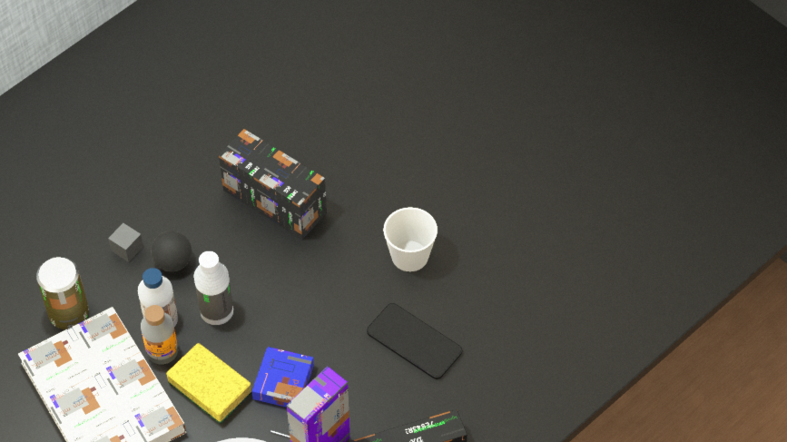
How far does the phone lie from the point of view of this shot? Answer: About 294 centimeters from the camera.
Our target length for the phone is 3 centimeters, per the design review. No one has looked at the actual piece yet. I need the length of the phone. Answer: Roughly 14 centimeters at its longest.
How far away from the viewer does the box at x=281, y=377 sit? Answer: 289 centimeters from the camera.
